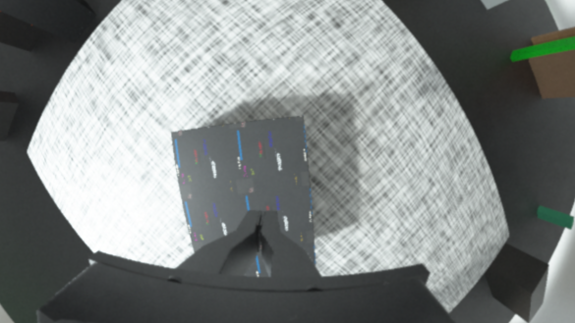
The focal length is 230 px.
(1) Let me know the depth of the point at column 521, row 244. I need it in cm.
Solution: 133.1 centimetres.
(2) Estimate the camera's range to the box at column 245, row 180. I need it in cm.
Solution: 23.2 centimetres.
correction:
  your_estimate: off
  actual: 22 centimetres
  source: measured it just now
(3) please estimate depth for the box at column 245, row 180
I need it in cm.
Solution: 22 centimetres.
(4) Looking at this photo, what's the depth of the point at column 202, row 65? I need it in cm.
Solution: 27.3 centimetres.
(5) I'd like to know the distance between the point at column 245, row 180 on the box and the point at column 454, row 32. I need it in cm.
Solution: 144.9 centimetres.
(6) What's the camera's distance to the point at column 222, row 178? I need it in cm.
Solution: 21.7 centimetres.
